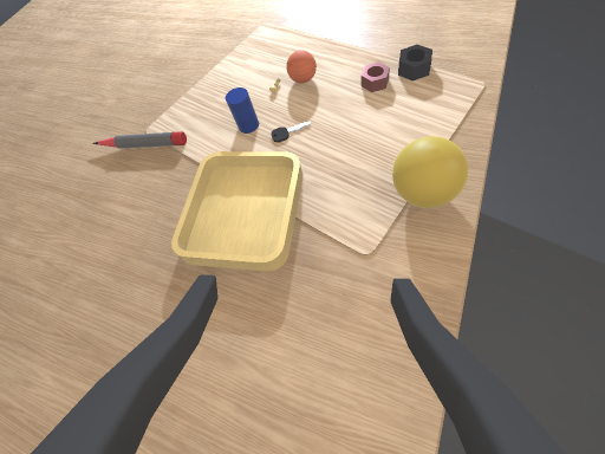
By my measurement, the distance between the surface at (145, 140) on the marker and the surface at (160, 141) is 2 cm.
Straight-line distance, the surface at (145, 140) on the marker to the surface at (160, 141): 2 cm.
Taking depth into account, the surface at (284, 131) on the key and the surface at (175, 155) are 14.7 cm apart.
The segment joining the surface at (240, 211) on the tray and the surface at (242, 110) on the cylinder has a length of 12.5 cm.
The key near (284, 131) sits 42 cm from the camera.
